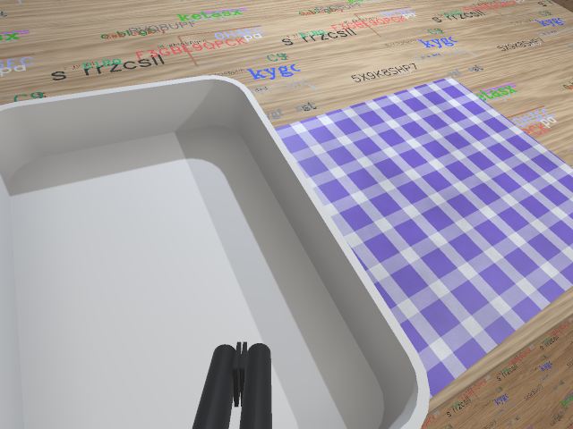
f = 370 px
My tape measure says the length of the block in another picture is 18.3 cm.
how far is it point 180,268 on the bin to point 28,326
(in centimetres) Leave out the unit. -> 9.7
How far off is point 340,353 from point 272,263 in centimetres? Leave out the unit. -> 8
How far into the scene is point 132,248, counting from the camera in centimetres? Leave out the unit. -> 27.2
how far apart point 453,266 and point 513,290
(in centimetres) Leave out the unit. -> 4.9
